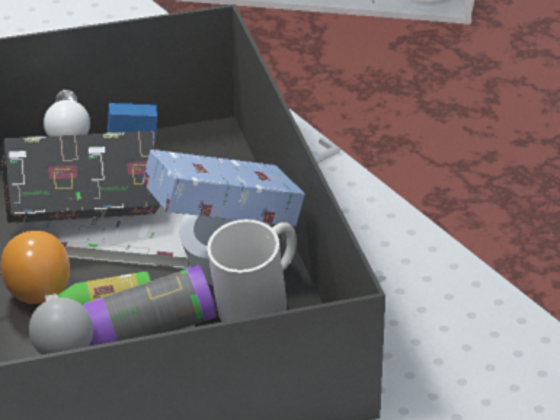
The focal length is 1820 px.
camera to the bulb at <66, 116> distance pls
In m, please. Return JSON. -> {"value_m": 2.17}
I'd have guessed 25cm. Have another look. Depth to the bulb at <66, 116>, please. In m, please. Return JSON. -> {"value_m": 2.17}
